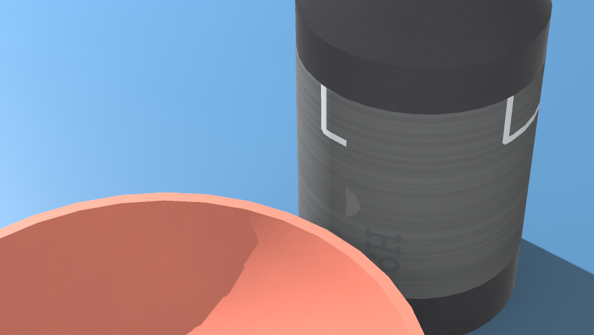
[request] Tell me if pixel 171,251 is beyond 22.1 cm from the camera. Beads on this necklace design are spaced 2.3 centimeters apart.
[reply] Yes
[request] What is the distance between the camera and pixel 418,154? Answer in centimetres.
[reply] 25.4 cm
